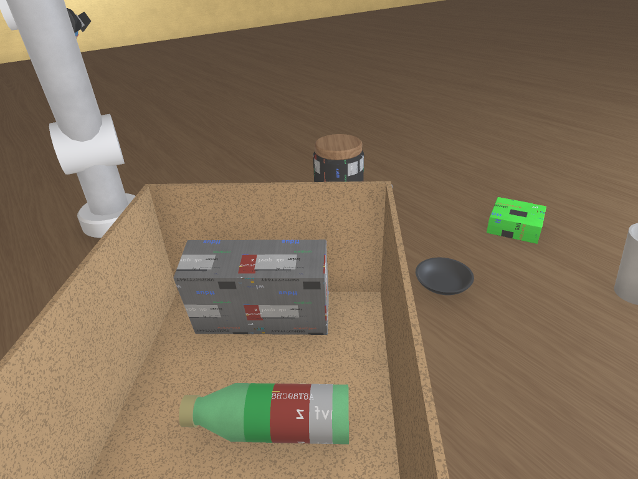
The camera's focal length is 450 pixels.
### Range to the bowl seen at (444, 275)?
approximately 25.3 inches

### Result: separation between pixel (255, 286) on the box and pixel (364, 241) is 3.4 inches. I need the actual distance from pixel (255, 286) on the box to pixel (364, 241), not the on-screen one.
3.4 inches

